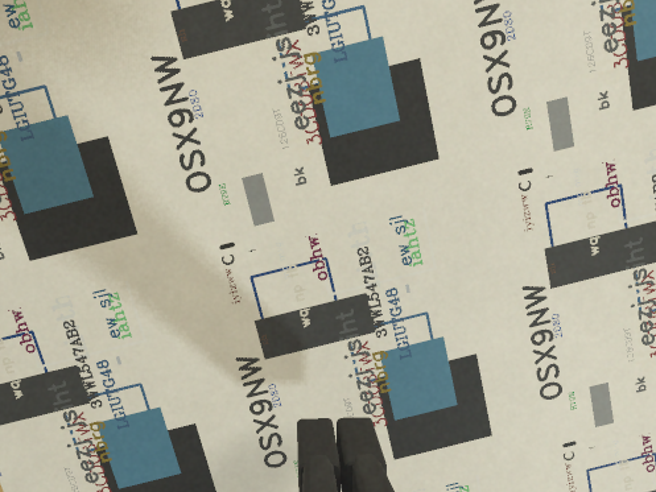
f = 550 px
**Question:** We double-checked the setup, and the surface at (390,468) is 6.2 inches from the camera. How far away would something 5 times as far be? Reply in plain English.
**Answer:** It works out to 31 inches.

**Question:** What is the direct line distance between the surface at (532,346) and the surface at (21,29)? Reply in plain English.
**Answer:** It comes to 6 inches.

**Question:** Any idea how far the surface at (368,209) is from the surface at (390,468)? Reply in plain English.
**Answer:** I get 2.9 inches.

